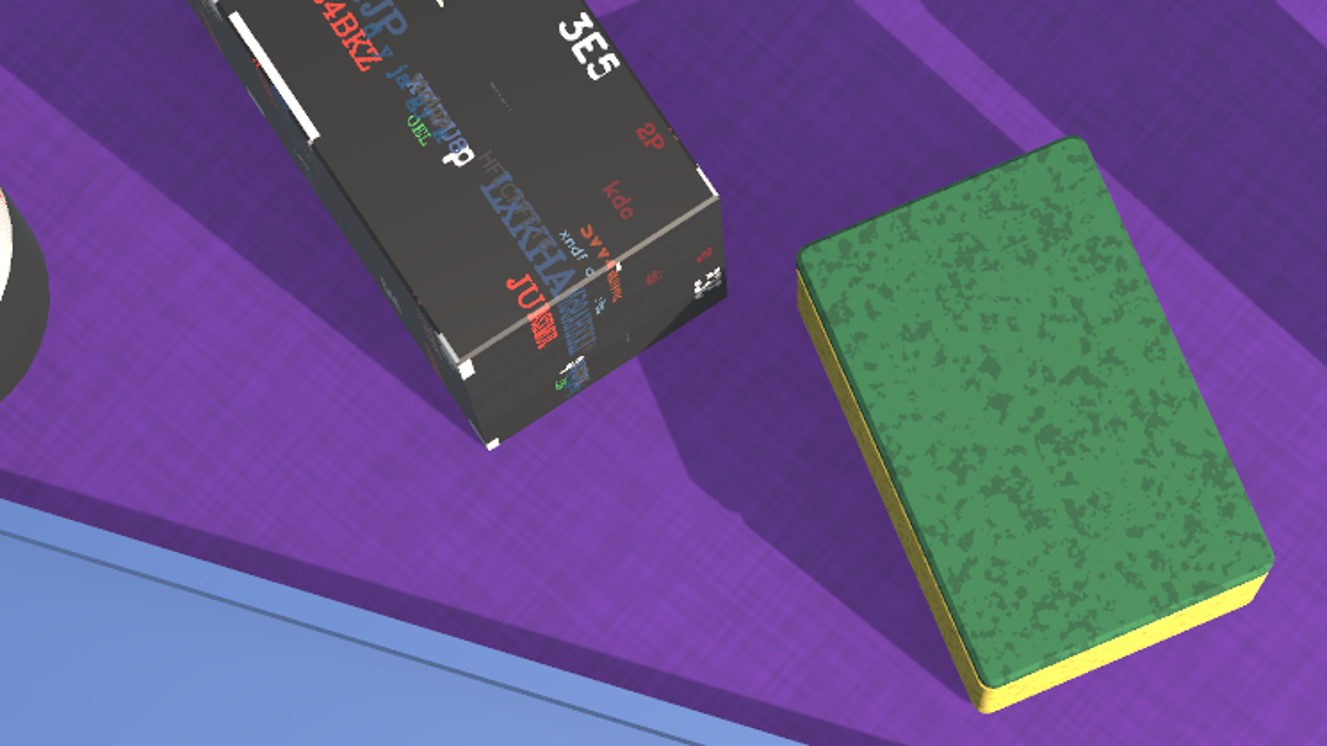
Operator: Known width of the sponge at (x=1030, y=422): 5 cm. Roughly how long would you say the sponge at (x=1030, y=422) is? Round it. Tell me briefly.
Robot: 8 cm.
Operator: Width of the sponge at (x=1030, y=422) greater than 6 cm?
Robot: No.
